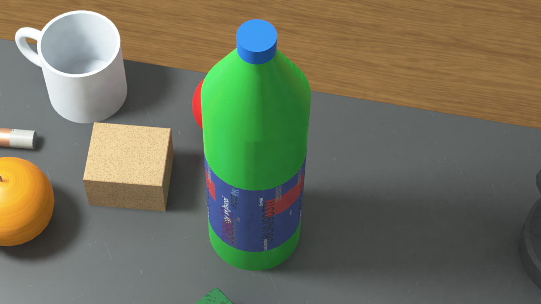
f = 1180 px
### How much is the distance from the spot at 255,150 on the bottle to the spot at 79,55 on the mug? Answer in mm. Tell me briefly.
About 365 mm apart.

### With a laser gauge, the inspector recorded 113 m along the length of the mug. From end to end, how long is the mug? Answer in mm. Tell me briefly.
I think there's been a mix-up: it looks like 113 mm, not 113 m.

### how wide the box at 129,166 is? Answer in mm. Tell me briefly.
83 mm

